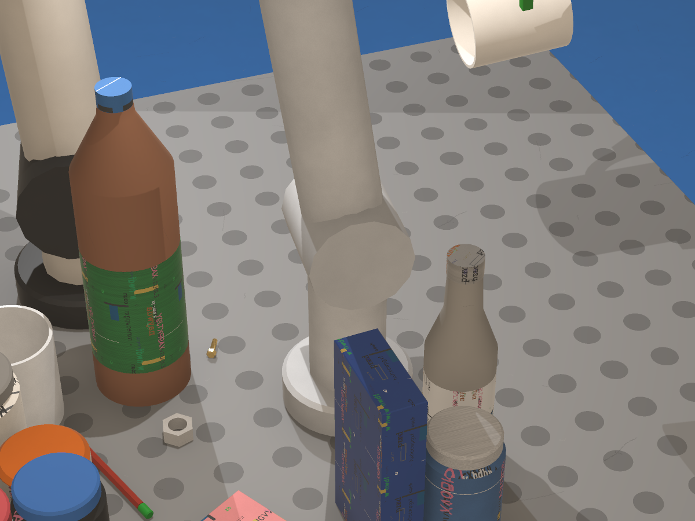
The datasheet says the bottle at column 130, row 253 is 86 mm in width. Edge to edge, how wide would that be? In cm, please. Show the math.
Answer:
Real span = 8.6 cm (from the question)
There's nothing to calculate: the width is 8.6 cm.
